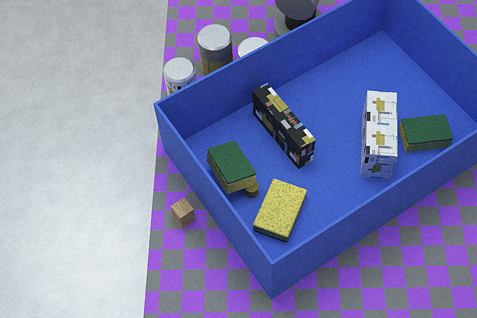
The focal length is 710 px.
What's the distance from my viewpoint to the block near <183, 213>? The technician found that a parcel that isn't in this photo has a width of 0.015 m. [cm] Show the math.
Real span ≈ 4.2 cm
Endpoints: (174, 218), (191, 207)
Apparent span = √((191 − 174)² + (218 − 207)²) = 20 px
Depth = focal length × real span ÷ apparent span = 710 × 4.2 ÷ 20 = 149.1 cm
